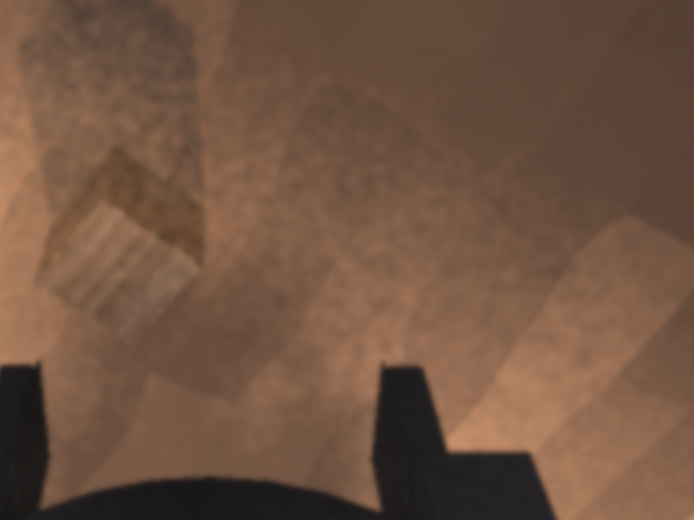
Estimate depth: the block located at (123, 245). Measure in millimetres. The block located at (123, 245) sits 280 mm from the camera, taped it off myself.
280
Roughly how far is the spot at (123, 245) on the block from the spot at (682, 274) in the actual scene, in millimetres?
182
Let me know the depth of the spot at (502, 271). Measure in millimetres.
340
